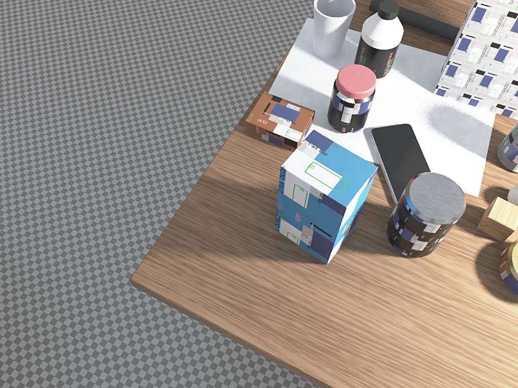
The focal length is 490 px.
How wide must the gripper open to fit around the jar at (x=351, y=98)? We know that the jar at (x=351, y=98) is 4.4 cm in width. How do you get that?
Physical size ≈ 4.4 cm (given)
So the width is 4.4 cm.
